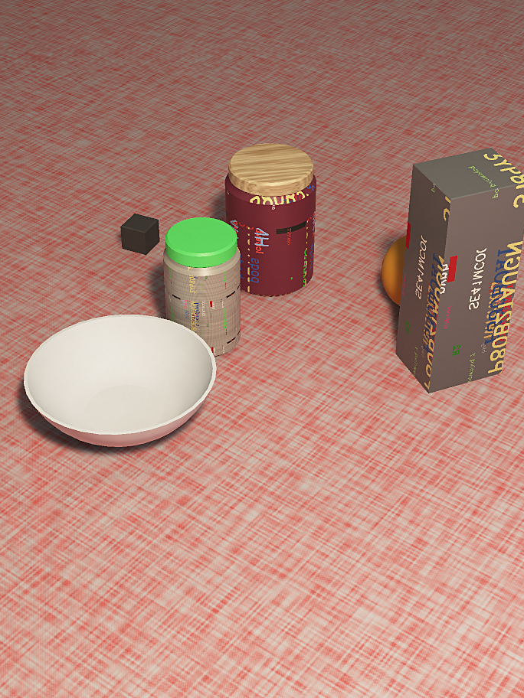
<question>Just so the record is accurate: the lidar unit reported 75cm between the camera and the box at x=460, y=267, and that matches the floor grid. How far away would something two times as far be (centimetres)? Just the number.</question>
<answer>150</answer>
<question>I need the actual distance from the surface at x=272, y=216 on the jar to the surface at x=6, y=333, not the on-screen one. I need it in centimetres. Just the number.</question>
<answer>20.8</answer>
